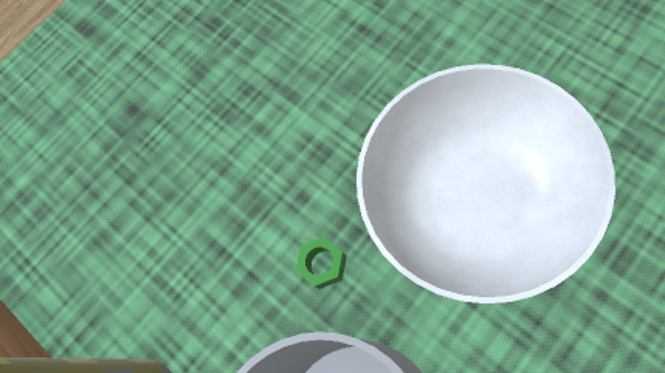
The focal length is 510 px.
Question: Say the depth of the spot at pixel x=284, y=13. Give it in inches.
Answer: 15 in

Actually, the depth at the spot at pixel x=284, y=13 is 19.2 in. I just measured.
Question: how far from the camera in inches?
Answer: 19.2 in

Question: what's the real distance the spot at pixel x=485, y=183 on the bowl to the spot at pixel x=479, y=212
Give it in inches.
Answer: 1 in

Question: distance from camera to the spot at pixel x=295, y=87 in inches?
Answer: 18 in

